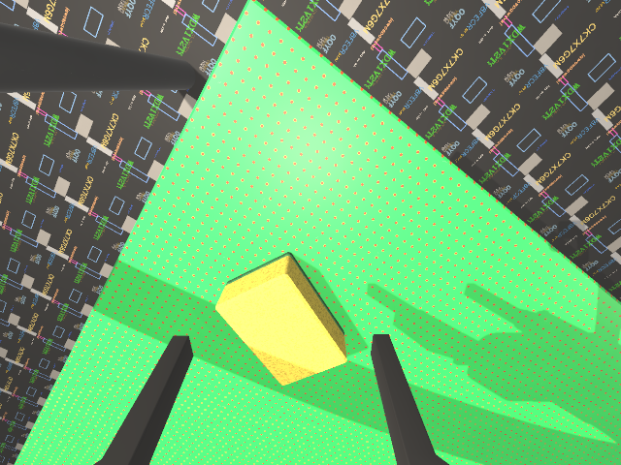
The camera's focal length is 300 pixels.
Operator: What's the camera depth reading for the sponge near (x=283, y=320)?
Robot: about 25.4 cm
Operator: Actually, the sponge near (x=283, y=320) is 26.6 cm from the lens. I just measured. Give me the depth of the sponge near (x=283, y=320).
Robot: 26.6 cm
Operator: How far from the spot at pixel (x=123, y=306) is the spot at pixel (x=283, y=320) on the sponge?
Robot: about 17.7 cm
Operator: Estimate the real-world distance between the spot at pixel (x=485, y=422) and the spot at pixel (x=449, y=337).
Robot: about 15.8 cm
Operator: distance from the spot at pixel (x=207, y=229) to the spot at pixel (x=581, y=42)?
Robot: about 135.2 cm
